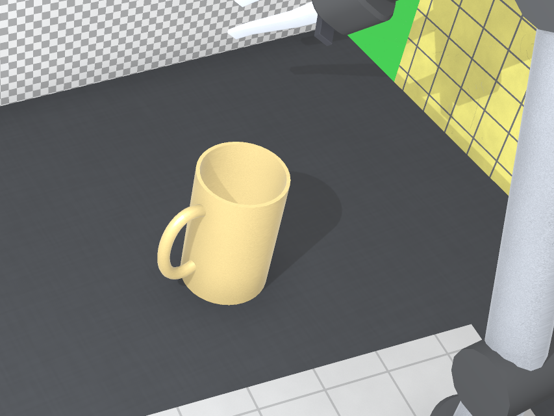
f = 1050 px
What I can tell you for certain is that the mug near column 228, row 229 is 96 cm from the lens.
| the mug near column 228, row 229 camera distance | 96 cm |
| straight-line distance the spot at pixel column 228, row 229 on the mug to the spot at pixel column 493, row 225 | 36.6 cm |
